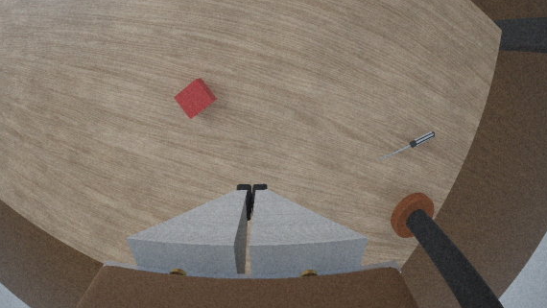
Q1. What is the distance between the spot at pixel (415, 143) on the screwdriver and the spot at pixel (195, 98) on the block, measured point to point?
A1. Around 34 centimetres, point to point.

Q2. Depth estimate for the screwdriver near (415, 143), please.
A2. I'd say 34 centimetres.

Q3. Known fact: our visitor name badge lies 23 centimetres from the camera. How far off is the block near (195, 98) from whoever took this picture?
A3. It's about 30 centimetres away.

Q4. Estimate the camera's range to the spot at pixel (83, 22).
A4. Close to 27 centimetres.

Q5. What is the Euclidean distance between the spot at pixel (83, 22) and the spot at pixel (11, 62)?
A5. My estimate is 25 centimetres.

